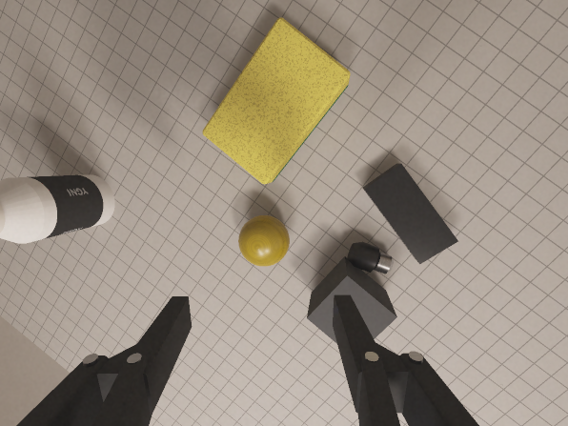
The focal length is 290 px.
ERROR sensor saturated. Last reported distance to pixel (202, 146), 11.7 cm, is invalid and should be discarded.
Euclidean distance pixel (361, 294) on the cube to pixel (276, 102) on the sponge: 15.4 cm.
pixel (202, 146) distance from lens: 26.1 cm.
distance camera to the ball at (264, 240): 22.2 cm.
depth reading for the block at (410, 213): 22.4 cm.
